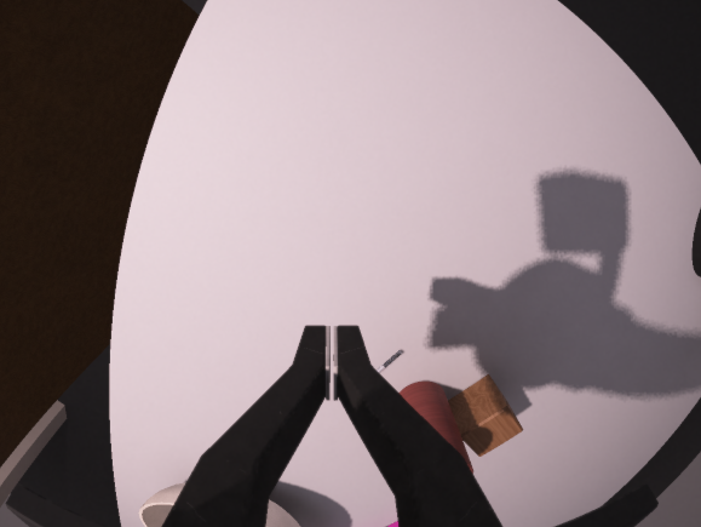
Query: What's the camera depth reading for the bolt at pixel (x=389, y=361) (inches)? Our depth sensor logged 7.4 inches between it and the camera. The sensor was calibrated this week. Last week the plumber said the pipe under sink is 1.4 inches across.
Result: 7.4 inches
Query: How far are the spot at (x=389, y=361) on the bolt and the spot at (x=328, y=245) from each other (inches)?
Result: 3.1 inches
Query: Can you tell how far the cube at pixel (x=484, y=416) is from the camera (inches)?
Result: 6.8 inches
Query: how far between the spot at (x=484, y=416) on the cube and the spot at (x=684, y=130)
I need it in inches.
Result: 53.6 inches
